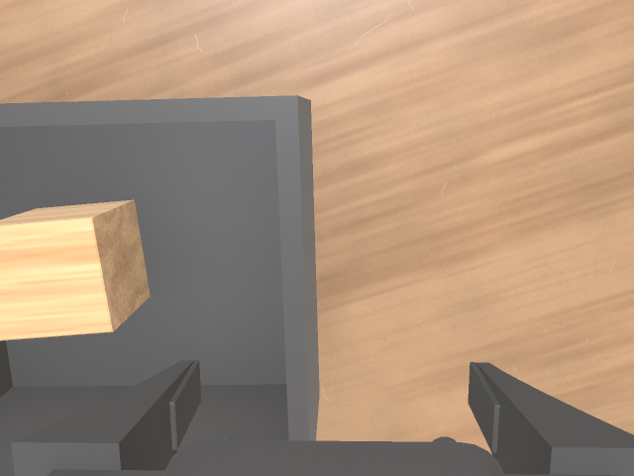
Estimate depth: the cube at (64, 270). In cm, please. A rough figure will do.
19

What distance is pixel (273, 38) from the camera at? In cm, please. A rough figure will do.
22

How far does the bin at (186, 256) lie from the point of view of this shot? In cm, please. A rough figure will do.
23

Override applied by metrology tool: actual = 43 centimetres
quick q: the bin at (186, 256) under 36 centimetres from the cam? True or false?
False.

